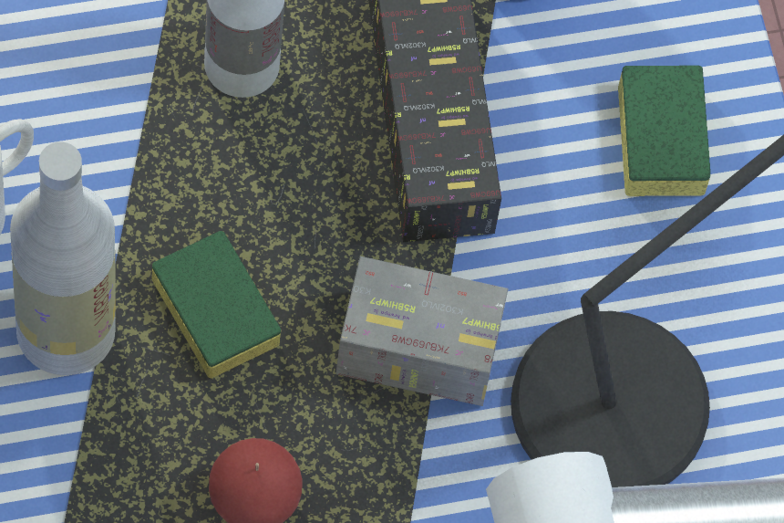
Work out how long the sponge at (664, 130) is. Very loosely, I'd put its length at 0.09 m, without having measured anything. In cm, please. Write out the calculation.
Distance from the camera ≈ 324.9 cm
Edges: (660, 66), (668, 195)
Apparent span = √((668 - 660)² + (195 - 66)²) = 129 px
Focal length ≈ 4090 px
Physical span = distance from the camera × apparent span / focal length = 324.9 × 129 / 4090 = 10.2 cm
